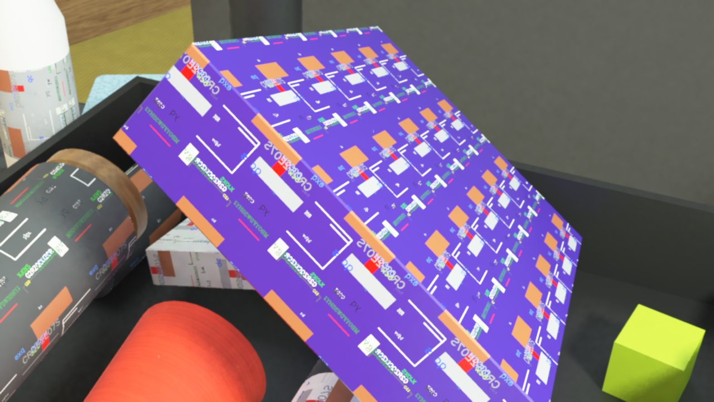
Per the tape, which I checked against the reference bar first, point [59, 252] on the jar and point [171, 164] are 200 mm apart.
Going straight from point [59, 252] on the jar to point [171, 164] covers 200 mm.
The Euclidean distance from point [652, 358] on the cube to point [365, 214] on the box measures 330 mm.
